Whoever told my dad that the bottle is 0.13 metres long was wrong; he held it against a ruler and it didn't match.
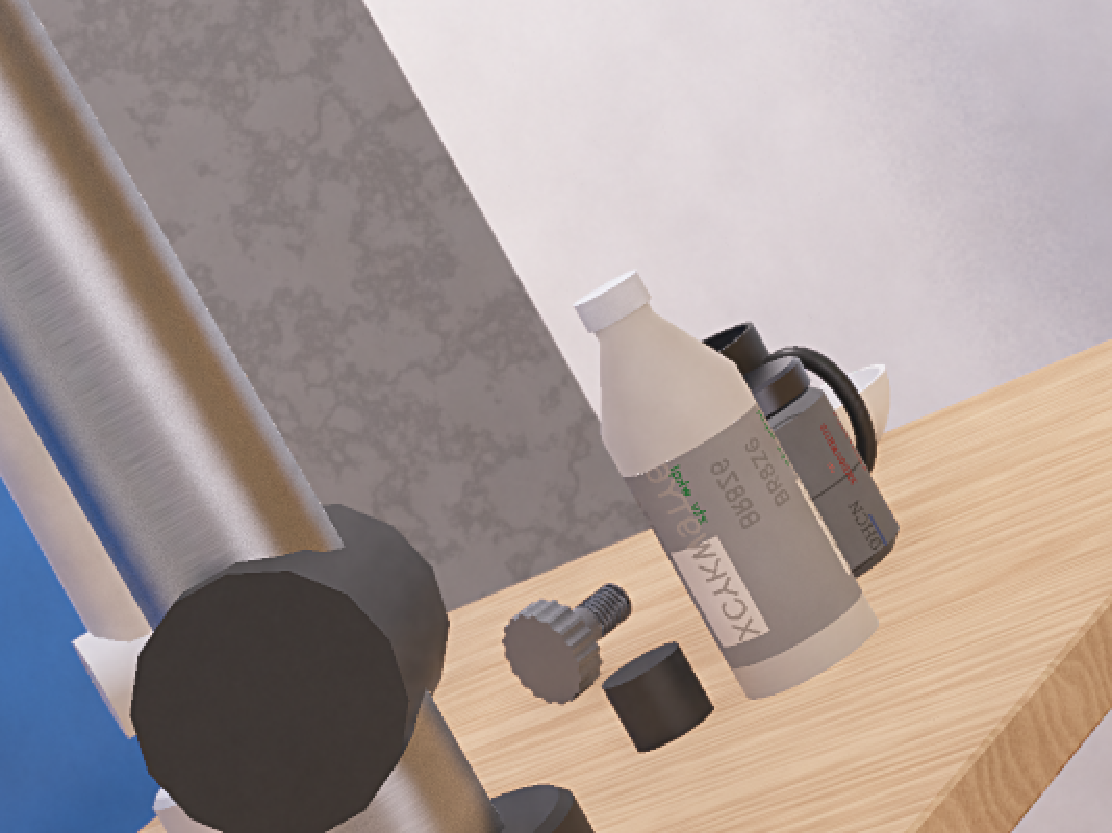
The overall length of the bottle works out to 0.18 metres.
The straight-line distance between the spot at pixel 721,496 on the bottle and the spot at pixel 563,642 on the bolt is 0.22 metres.
